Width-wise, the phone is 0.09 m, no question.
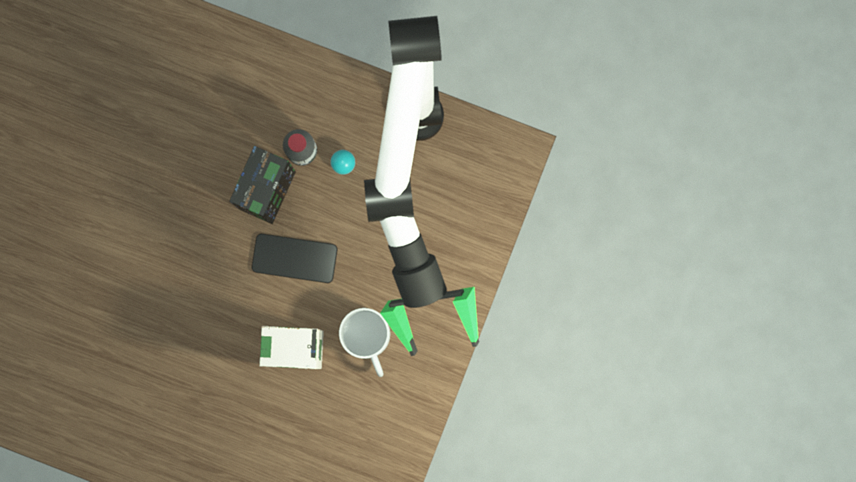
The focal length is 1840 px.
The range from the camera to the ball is 4.09 m.
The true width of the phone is 0.09 m.
